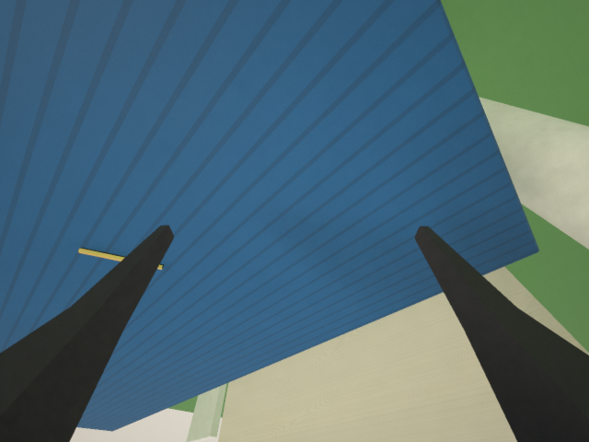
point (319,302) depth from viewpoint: 0.2 m
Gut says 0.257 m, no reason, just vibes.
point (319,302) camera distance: 0.2 m
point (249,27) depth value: 0.083 m
